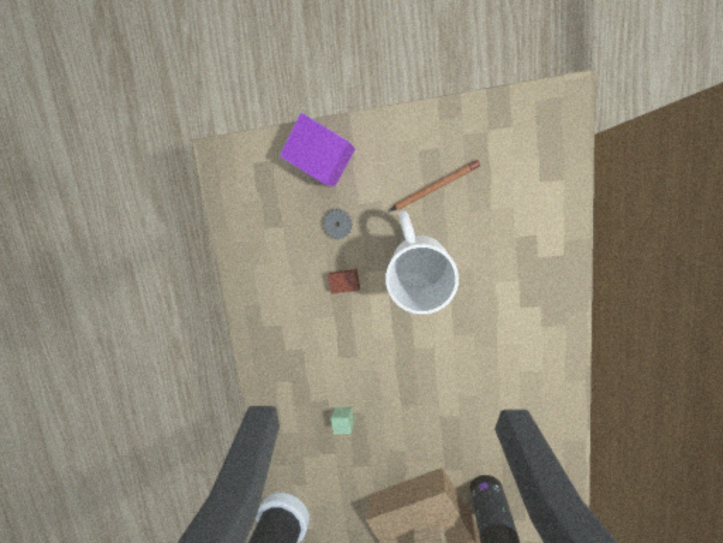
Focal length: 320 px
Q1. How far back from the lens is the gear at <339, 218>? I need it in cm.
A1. Roughly 43.7cm from the viewpoint.

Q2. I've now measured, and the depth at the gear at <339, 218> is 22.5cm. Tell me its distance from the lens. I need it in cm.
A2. 22.5cm.

